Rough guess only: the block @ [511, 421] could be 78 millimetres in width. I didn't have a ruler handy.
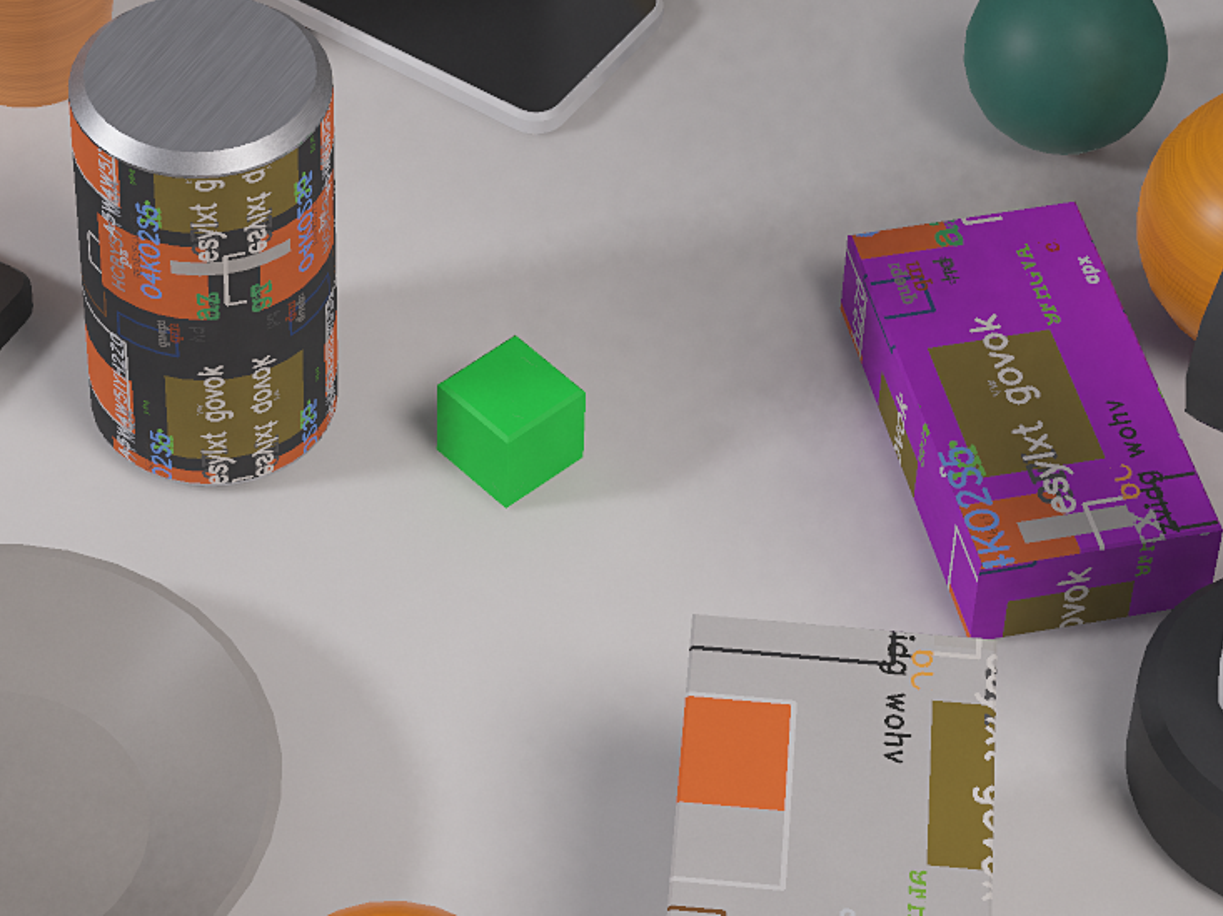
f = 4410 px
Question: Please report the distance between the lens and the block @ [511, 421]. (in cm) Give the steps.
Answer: Physical size ≈ 3.9 cm
Edge pixels: (451, 460), (570, 380)
Apparent size = √((570 - 451)² + (460 - 380)²) = 143 px
Distance = focal length · physical size / apparent size = 4410 · 3.9 / 143 = 120.3 cm
